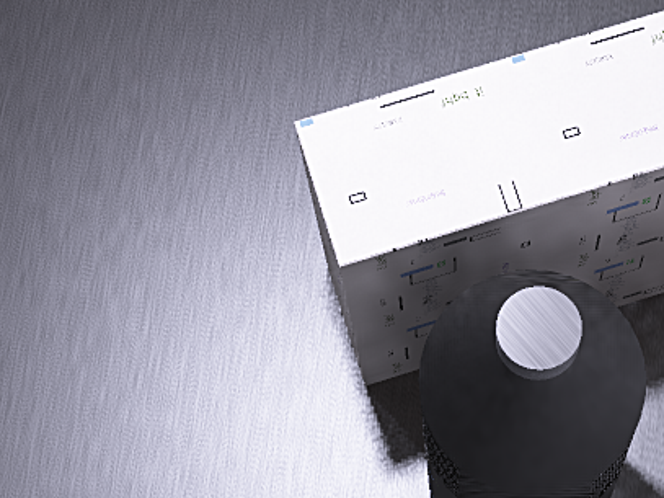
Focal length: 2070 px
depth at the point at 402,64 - 1086 mm
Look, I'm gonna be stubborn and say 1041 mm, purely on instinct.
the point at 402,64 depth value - 1086 mm
